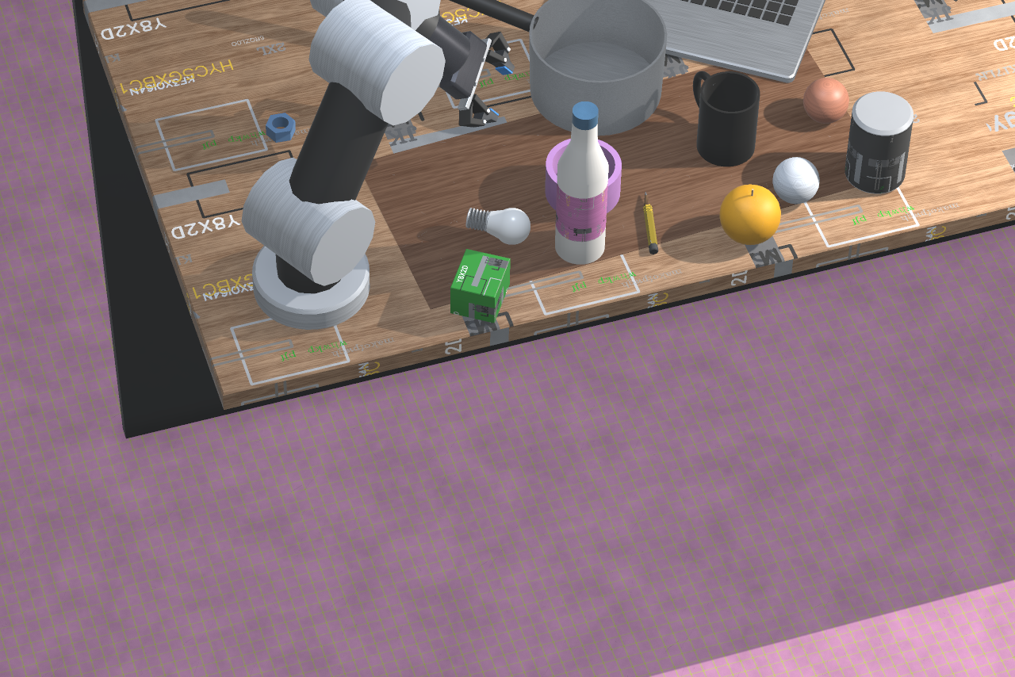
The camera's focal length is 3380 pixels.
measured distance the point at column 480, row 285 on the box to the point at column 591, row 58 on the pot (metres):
0.45
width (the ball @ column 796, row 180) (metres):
0.06
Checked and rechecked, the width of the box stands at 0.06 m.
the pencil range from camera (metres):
3.81
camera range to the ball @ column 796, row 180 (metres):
3.81
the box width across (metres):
0.06
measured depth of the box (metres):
3.7
